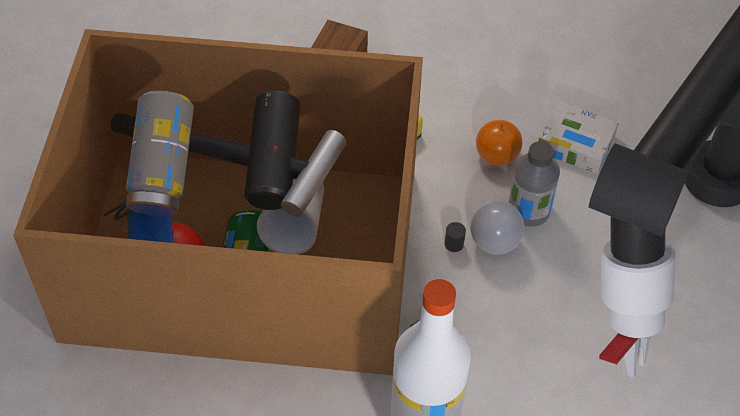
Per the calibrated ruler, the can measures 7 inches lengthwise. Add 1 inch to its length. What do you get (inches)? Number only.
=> 8
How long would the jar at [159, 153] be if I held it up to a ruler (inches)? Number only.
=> 6.9
